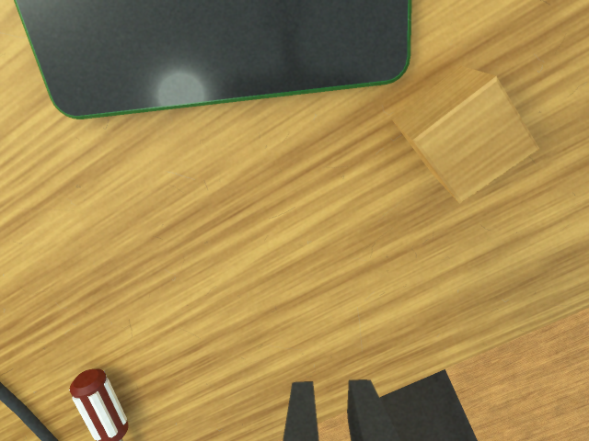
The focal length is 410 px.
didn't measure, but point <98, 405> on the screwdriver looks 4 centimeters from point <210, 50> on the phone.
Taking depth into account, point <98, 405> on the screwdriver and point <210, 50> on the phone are 21 centimeters apart.
